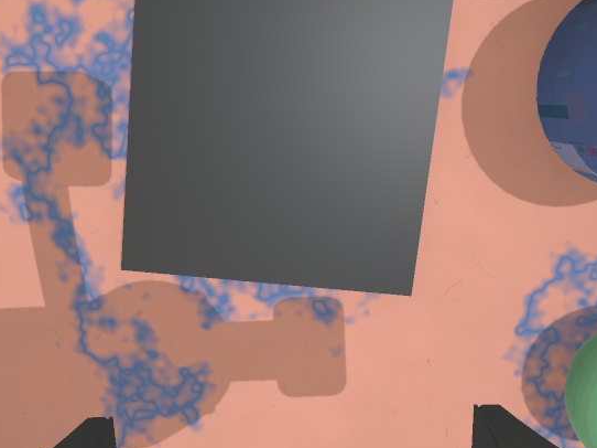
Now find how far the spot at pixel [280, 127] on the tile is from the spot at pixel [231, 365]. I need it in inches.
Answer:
3.7 inches
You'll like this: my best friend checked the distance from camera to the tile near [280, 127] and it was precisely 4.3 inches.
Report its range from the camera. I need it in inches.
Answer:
4.3 inches
